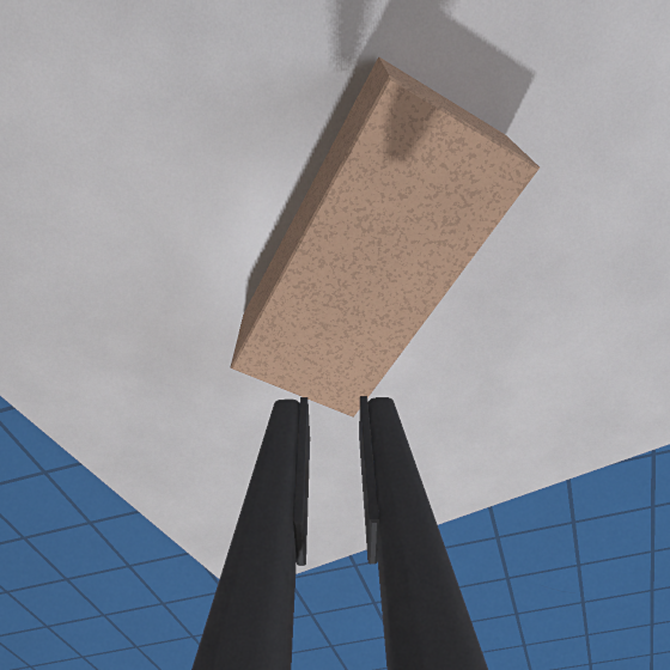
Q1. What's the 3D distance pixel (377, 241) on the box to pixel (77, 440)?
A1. Roughly 20.4 centimeters in a straight line.

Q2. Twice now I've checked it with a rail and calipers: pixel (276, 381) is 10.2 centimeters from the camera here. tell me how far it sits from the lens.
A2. The stated value is 10.2 centimeters.

